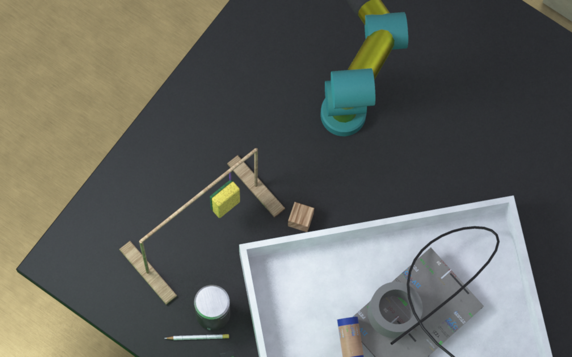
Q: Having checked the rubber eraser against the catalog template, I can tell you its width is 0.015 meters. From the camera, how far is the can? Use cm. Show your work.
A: True size ≈ 7.2 cm
Opposite edges: (195, 309), (229, 305)
Apparent size = √((229 − 195)² + (309 − 305)²) = 34 px
Focal length ≈ 1760 px
Depth = focal length × true size / apparent size = 1760 × 7.2 / 34 = 372.7 cm
